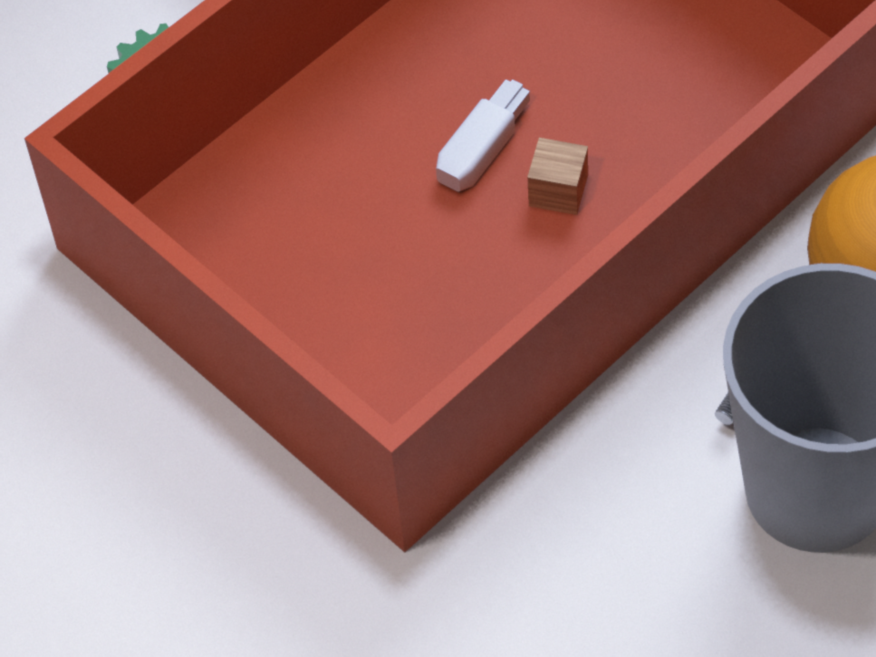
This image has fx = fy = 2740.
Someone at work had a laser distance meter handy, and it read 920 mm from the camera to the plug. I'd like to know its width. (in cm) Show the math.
Depth = 92.0 cm (given)
Edges: (465, 121), (500, 149)
Span in pixels = √((500 - 465)² + (149 - 121)²) = 45 px
Real span = depth × span in pixels / focal length = 92.0 × 45 / 2740 = 1.5 cm
